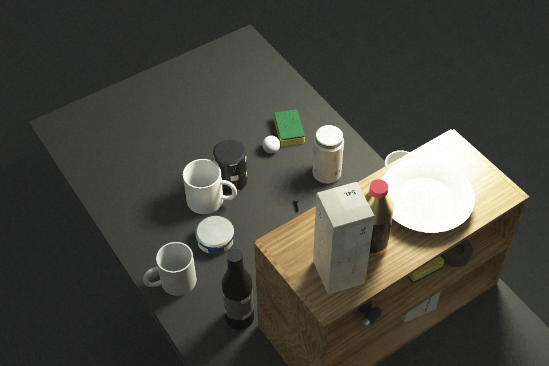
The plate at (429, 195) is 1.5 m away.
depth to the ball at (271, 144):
1.92 m
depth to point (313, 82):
3.06 m
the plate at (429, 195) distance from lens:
1.5 m
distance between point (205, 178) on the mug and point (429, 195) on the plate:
0.57 m
